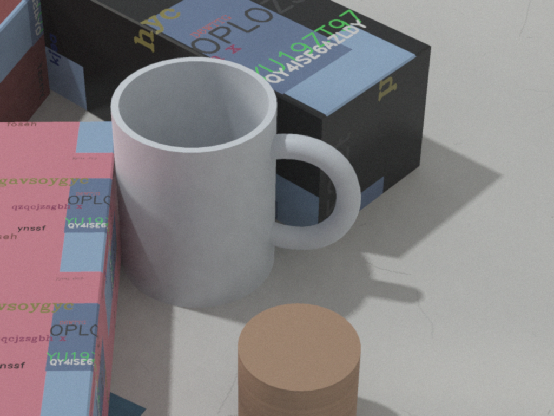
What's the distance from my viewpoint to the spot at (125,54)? 25.5 inches from the camera.
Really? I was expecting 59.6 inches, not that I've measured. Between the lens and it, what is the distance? The camera is 25.5 inches from the spot at (125,54).
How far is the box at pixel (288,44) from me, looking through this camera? Somewhere near 24.3 inches.
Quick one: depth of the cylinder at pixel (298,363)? Roughly 19.7 inches.
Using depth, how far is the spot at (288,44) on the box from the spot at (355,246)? ~3.7 inches
